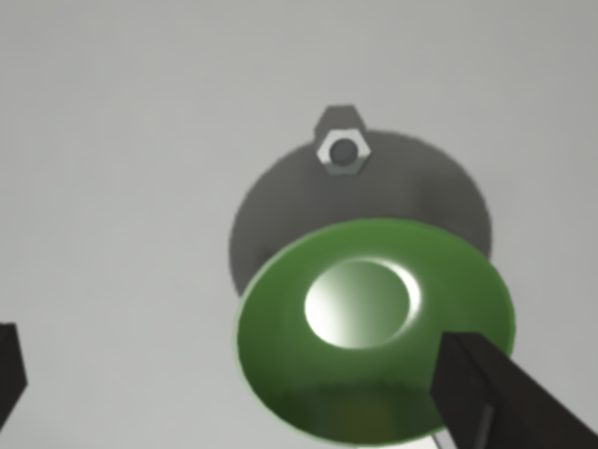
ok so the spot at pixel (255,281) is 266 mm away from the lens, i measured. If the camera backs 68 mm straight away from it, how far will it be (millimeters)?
334 mm
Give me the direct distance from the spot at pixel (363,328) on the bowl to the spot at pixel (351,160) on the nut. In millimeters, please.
120 mm
